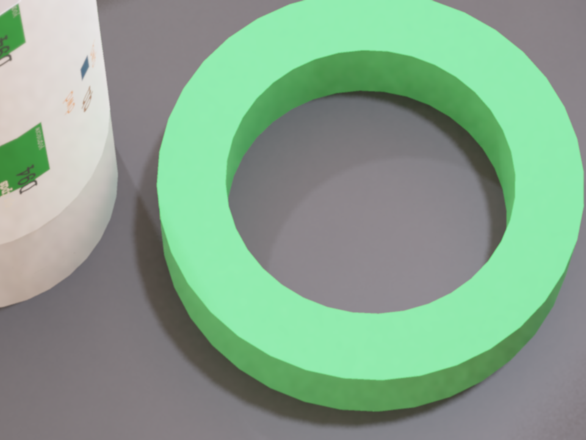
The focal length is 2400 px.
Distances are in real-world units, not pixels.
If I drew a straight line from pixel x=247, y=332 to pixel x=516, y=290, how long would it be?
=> About 7 cm apart.
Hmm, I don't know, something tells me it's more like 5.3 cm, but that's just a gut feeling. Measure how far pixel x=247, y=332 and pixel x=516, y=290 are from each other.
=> Around 7 cm, point to point.
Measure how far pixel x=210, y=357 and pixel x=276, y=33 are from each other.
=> approx 8.9 cm
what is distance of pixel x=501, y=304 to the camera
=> Maybe 61.3 cm.
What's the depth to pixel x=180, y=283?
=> About 62.6 cm from the camera.
